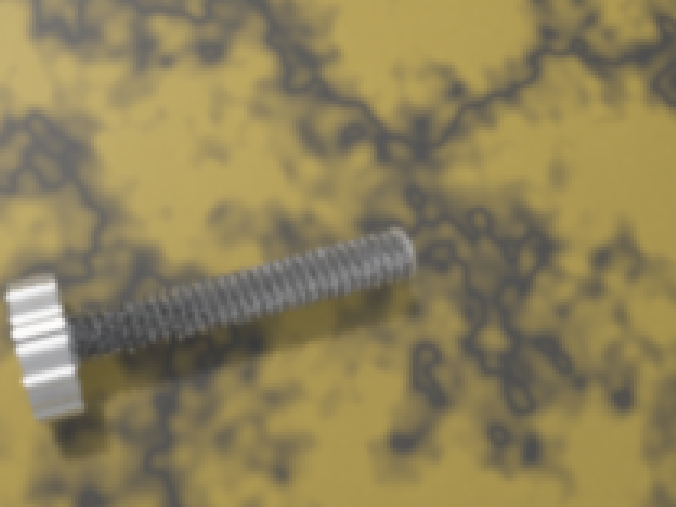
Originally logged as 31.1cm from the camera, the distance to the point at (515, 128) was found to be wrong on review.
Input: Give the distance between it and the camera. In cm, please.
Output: 15.1 cm
